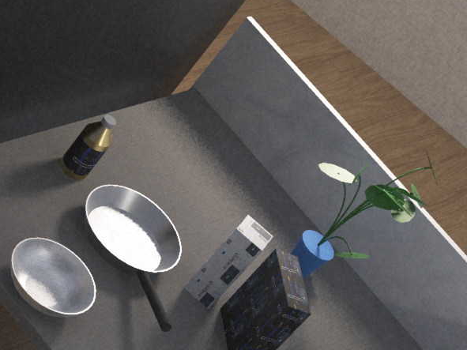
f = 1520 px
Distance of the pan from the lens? 3.3 m.
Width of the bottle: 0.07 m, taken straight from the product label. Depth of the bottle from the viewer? 3.35 m.
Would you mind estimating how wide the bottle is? 0.07 m.
